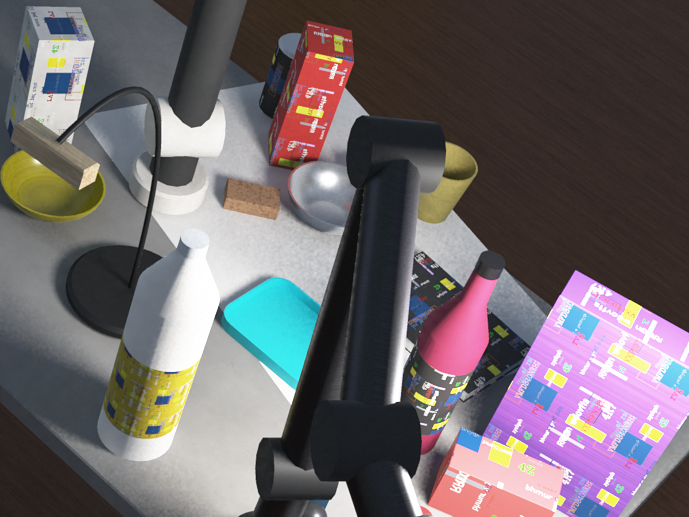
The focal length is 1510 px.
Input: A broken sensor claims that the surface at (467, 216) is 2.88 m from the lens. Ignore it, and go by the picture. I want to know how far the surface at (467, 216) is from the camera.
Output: 3.51 m
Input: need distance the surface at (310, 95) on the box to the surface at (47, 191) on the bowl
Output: 0.38 m
